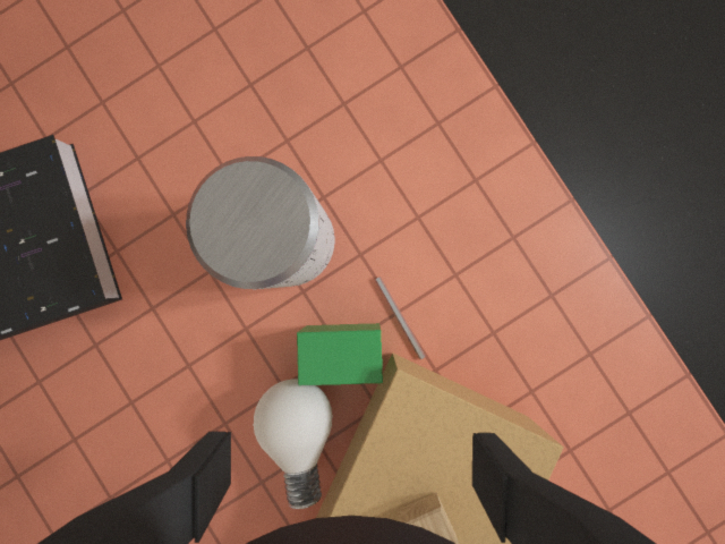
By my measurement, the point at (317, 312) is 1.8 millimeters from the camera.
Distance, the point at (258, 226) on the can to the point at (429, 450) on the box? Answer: 179 millimeters.
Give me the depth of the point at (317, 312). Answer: I think there's been a mix-up: it looks like 330 millimeters, not 1.8 millimeters.
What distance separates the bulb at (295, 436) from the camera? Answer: 272 millimeters.
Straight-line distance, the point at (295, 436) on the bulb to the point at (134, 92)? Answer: 302 millimeters.
